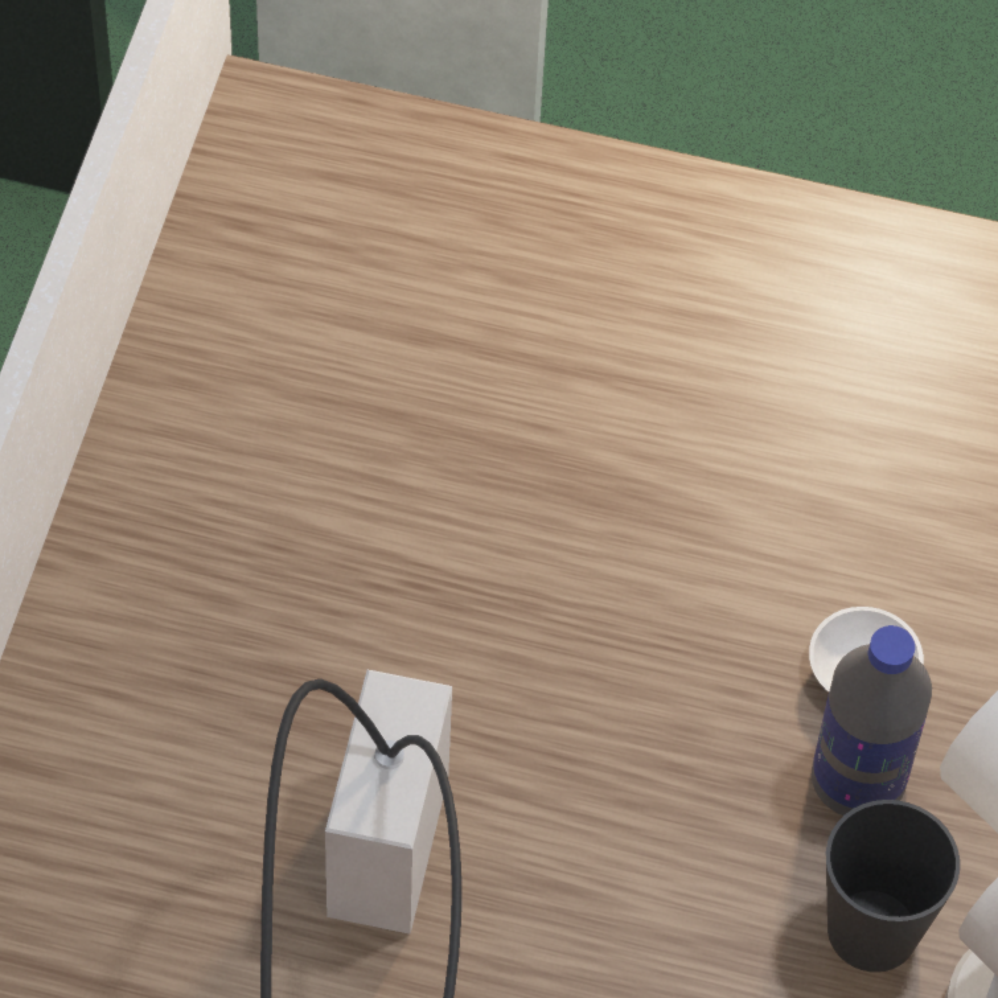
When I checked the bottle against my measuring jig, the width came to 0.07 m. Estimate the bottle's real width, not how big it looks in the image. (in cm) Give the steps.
Actual size = 7.0 cm (from the question)
No estimate is needed, so the answer is 7.0 cm.
